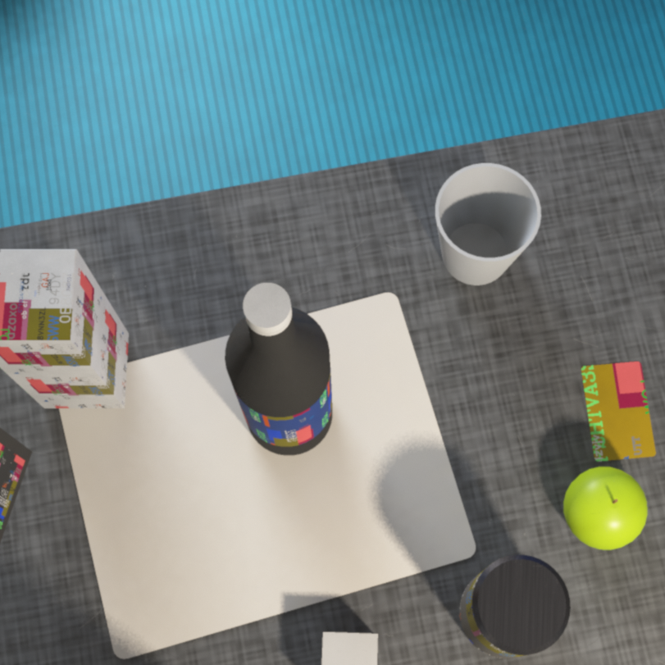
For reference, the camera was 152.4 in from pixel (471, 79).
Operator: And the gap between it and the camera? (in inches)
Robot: It's 152.4 in, as stated.
